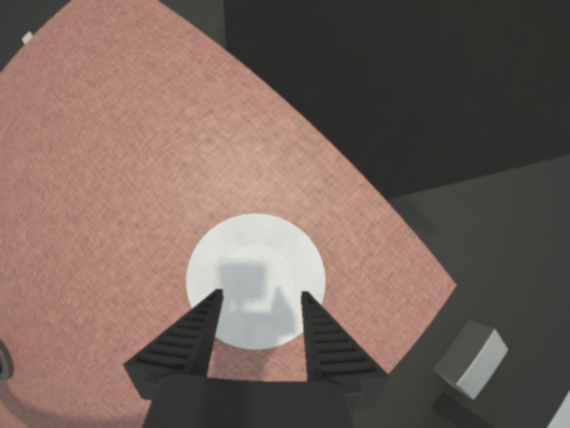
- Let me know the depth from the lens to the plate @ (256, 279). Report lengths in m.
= 0.32
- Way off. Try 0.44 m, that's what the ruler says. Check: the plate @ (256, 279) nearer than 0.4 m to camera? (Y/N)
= N
